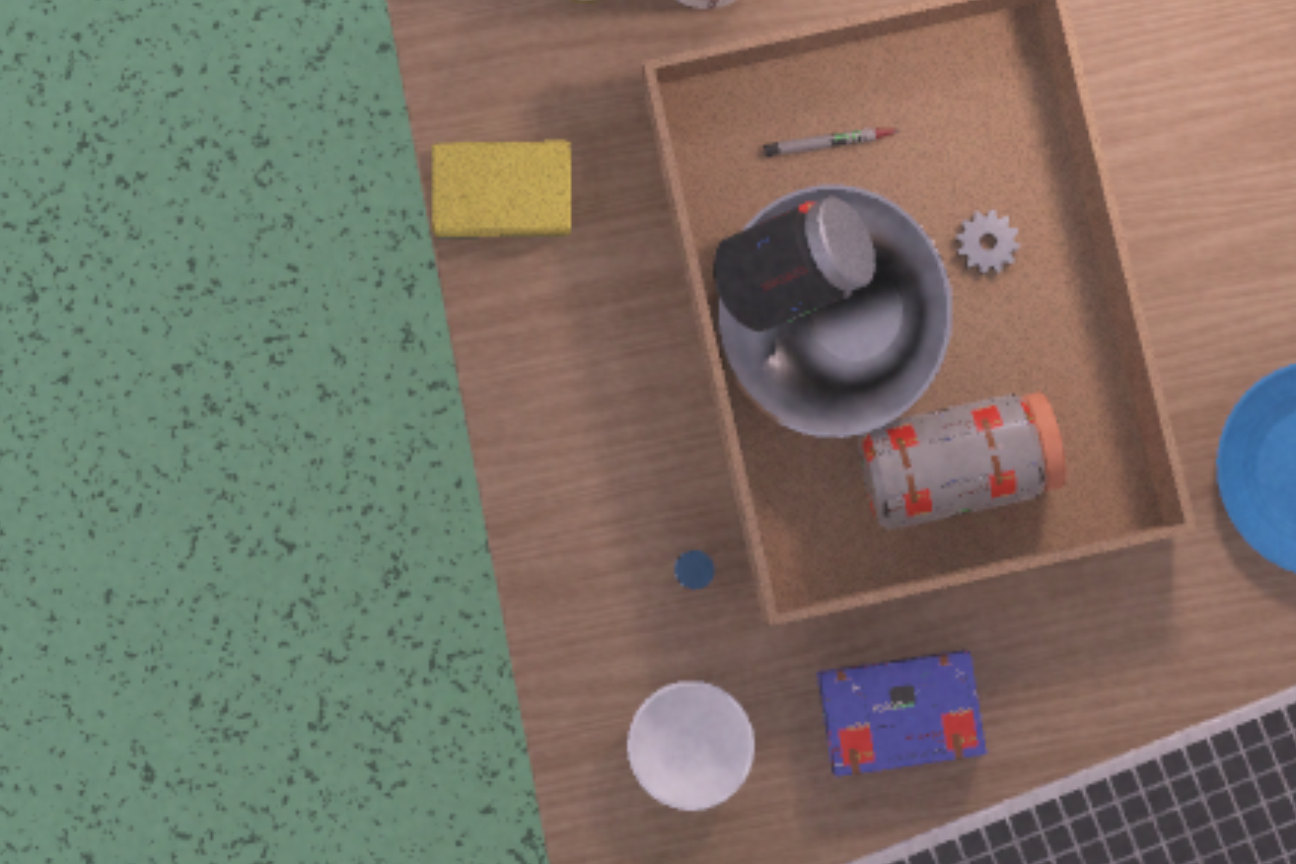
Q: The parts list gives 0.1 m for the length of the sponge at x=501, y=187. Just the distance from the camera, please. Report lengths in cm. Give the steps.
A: Real size = 10.0 cm (given)
Edges: (433, 189), (569, 189)
Size in the image = 569 - 433 = 136 px
Focal length ≈ 2750 px
Distance = focal length · real size / size in the image = 2750 · 10.0 / 136 = 202.2 cm
